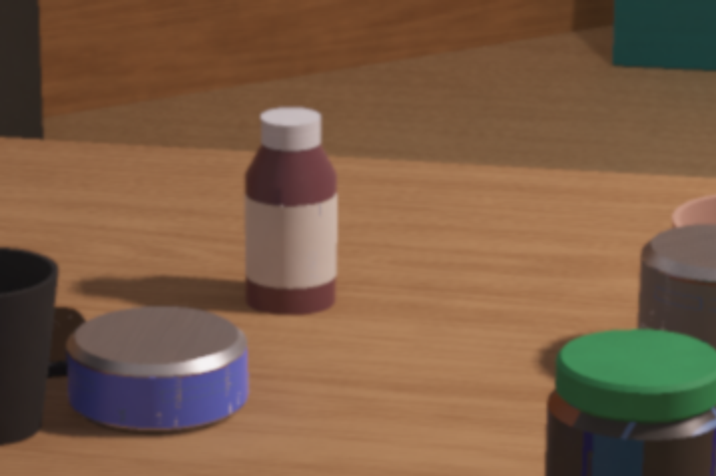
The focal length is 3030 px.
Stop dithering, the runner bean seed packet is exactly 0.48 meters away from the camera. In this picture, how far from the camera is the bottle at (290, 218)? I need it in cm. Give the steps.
True size ≈ 4.5 cm
Opposite edges: (246, 212), (336, 212)
Apparent size = 336 - 246 = 90 px
Distance from the camera = focal length * true size / apparent size = 3030 * 4.5 / 90 = 151.5 cm
